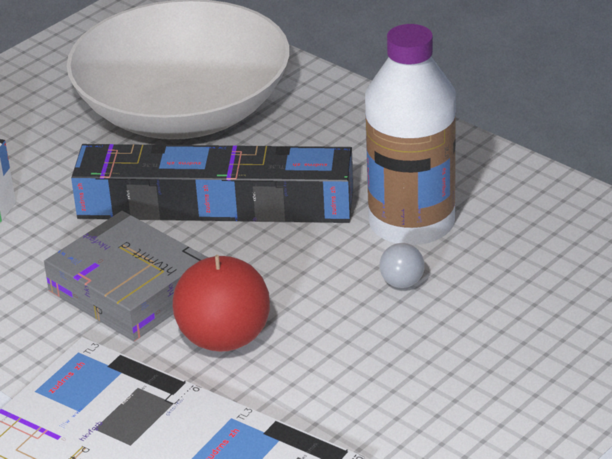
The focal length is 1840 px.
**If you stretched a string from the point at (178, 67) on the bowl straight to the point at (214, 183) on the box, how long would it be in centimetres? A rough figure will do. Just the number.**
20

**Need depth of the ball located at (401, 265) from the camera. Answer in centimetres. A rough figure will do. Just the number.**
122

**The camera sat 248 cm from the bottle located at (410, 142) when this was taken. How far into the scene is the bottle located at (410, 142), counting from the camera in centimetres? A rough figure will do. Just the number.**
248

